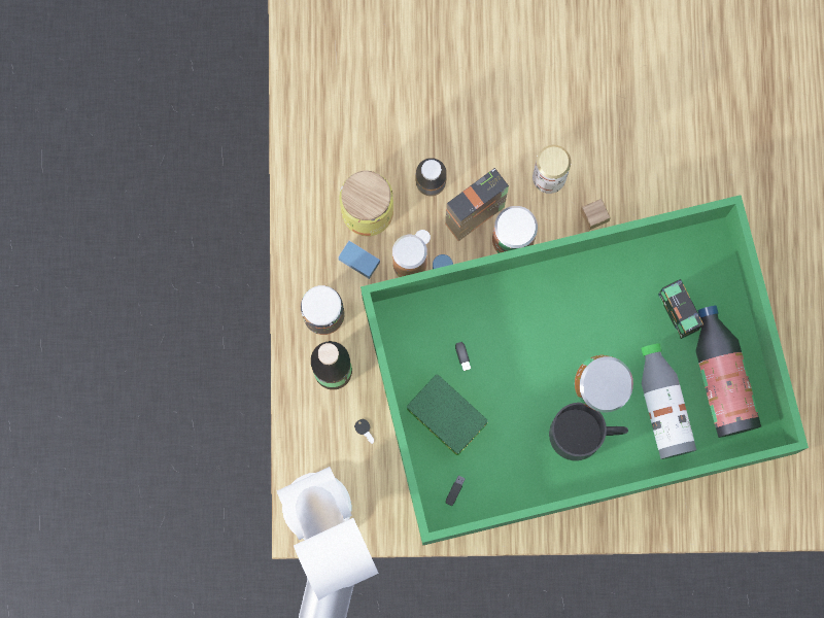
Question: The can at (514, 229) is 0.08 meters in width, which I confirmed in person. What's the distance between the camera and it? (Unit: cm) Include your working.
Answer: Actual span: about 8.0 cm (given)
Opposite edges: (493, 232), (536, 222)
Apparent span = sqrt((536 - 493)^2 + (232 - 222)^2) = 44 px
Focal length: about 2490 px
Distance = focal length * actual span / apparent span = 2490 * 8.0 / 44 = 452.7 cm
